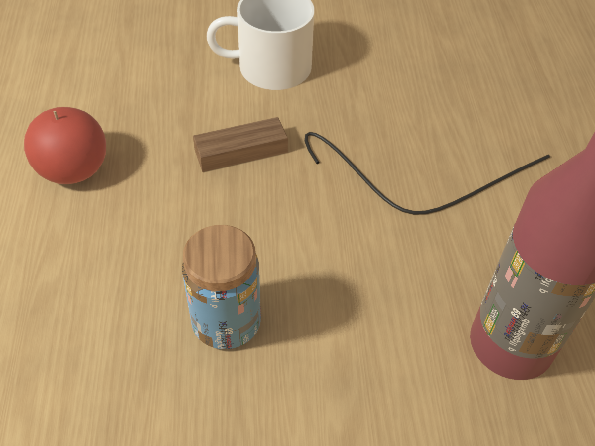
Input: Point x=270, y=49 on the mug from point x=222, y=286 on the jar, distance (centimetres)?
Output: 35 centimetres
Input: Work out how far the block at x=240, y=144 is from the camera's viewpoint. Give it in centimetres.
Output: 75.9 centimetres
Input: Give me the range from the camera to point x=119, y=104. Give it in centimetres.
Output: 82.9 centimetres
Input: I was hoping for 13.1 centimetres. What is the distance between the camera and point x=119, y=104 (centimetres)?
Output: 82.9 centimetres
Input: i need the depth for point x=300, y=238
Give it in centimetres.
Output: 71.4 centimetres
